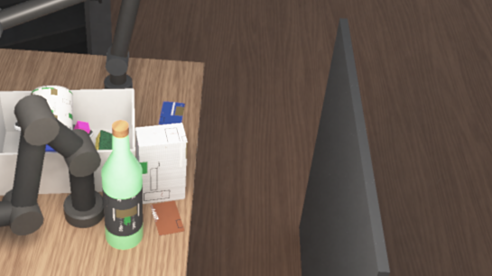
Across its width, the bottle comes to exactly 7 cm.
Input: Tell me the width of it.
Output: 7 cm
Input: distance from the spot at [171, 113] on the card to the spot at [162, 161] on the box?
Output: Around 30 cm
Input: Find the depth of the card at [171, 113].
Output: Around 173 cm
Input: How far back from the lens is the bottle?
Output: Around 132 cm
